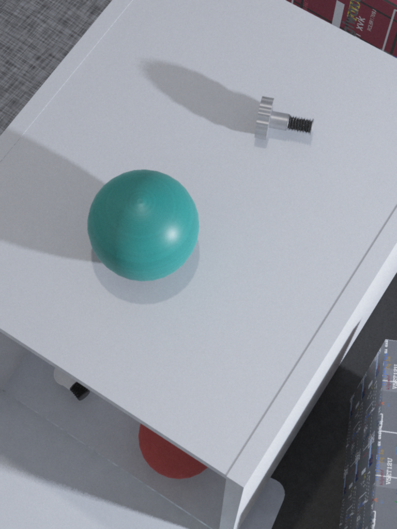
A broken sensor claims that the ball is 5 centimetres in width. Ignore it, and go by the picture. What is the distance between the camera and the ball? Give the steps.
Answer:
Actual size ~ 6.8 cm
Endpoints: (87, 225), (198, 225)
Size in the image = 198 - 87 = 111 px
Focal length ~ 960 px
Depth = focal length * actual size / size in the image = 960 * 6.8 / 111 = 58.8 cm
